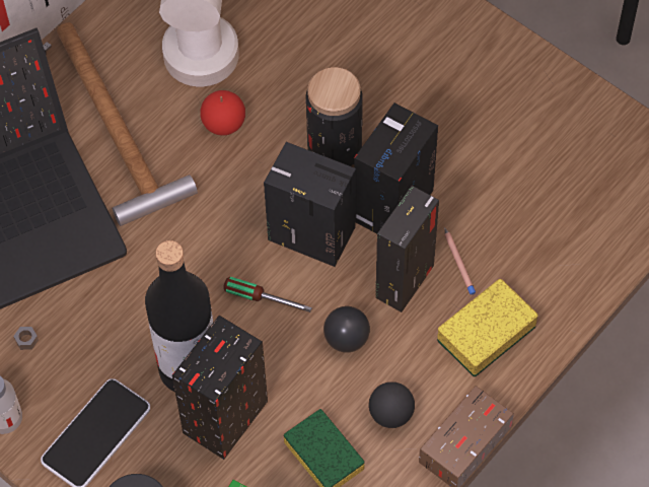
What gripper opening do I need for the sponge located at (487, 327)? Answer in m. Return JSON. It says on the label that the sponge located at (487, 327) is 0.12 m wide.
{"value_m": 0.12}
